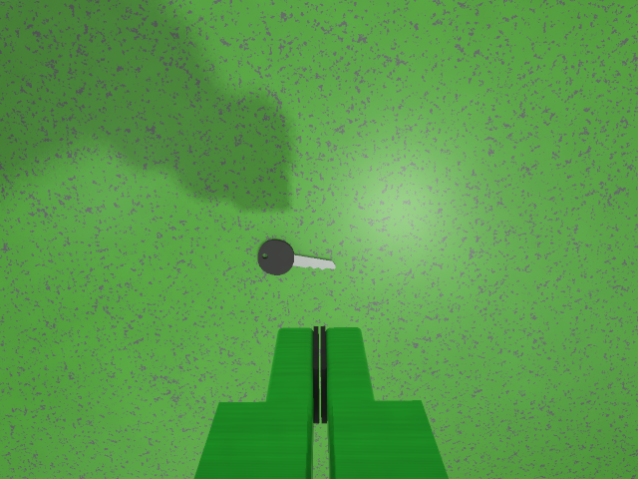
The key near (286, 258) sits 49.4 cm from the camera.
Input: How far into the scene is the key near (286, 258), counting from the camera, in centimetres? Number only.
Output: 49.4
